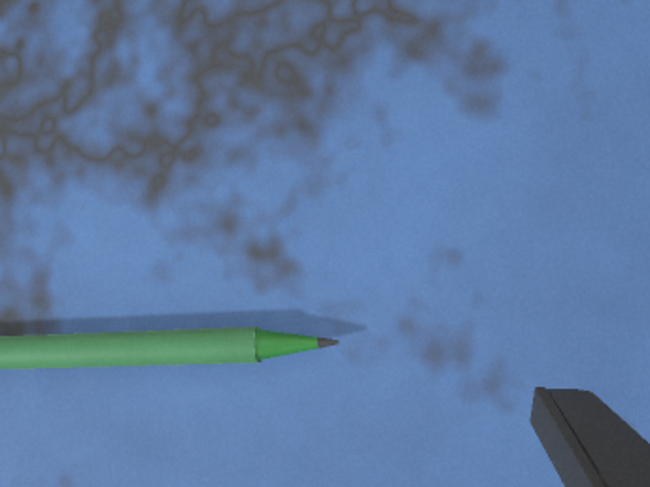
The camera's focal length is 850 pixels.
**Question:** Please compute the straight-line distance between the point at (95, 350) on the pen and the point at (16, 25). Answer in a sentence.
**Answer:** From the point at (95, 350) on the pen to the point at (16, 25) it is 11.1 centimetres.

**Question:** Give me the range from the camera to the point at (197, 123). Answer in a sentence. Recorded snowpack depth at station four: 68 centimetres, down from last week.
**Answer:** The camera is separated from the point at (197, 123) by 25.3 centimetres.

